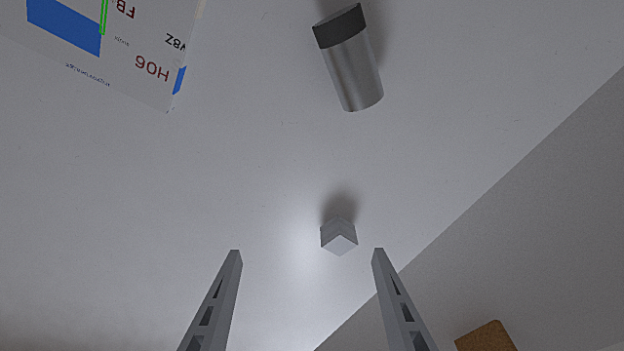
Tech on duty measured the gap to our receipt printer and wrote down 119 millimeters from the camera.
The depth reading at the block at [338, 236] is 264 millimeters.
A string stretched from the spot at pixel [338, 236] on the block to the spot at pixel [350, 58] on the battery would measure 180 millimeters.
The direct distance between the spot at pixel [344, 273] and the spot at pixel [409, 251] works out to 100 millimeters.
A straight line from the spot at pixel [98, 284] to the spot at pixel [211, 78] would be 390 millimeters long.
